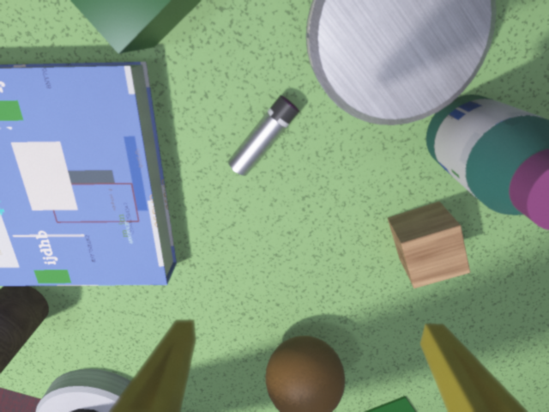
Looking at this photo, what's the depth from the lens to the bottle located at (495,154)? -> 16.4 centimetres
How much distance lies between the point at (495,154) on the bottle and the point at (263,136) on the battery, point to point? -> 11.5 centimetres
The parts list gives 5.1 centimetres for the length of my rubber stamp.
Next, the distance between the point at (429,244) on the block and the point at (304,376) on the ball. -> 11.6 centimetres
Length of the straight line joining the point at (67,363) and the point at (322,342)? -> 20.9 centimetres
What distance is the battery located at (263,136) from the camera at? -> 21.8 centimetres
